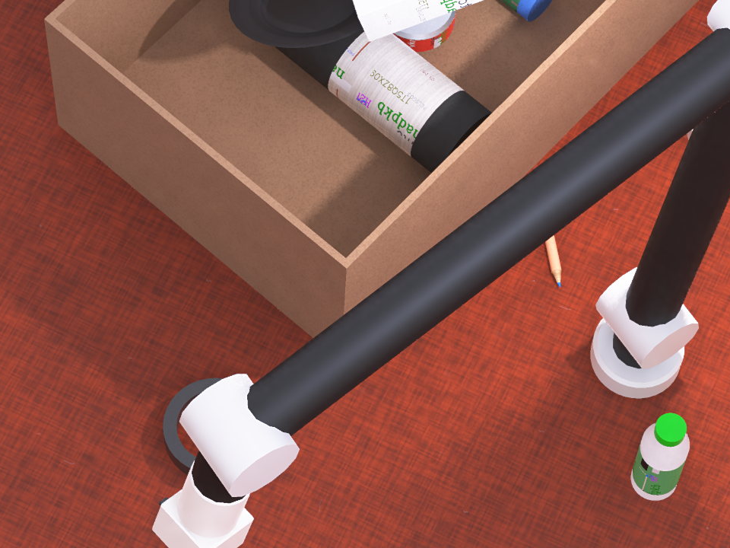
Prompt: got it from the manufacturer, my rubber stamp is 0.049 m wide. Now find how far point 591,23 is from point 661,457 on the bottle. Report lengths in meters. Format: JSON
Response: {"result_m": 0.44}

